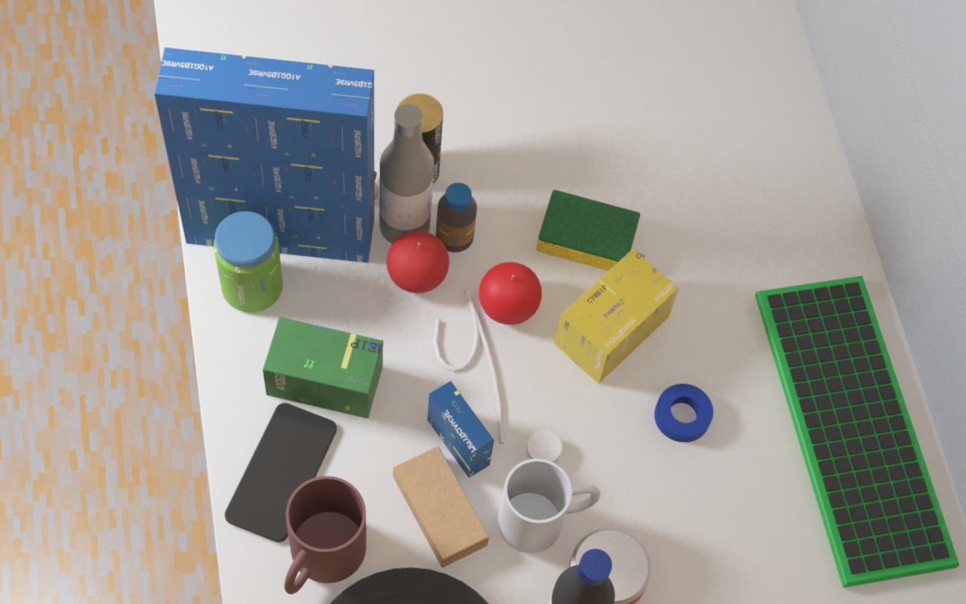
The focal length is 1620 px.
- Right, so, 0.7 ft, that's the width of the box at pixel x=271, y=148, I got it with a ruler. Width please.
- 0.7 ft
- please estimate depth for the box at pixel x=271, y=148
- 5.4 ft
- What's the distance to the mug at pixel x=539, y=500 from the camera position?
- 5.6 ft
